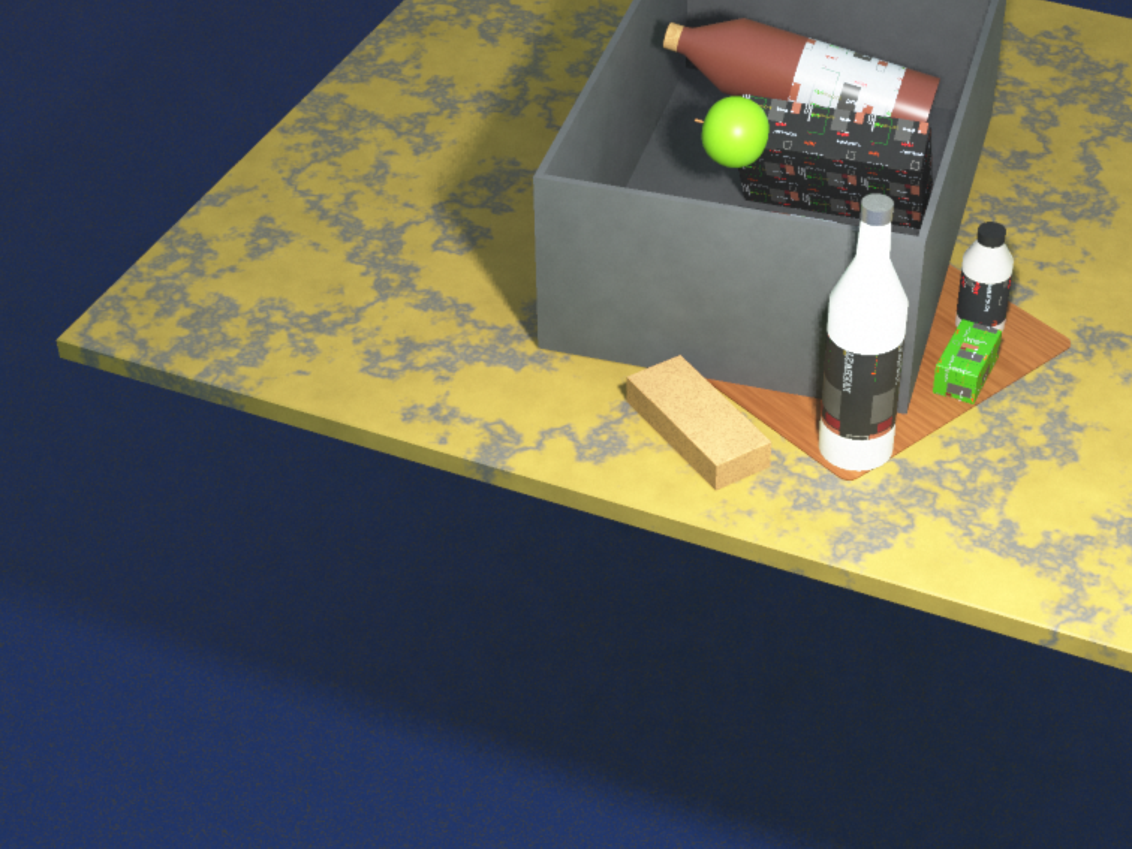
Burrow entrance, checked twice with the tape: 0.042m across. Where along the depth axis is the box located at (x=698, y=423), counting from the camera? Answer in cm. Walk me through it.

Real size ≈ 7.4 cm
Endpoints: (673, 446), (722, 397)
Size in the image = √((722 - 673)² + (446 - 397)²) = 69 px
Focal length ≈ 2210 px
Distance from the camera = focal length · real size / size in the image = 2210 · 7.4 / 69 = 237.0 cm
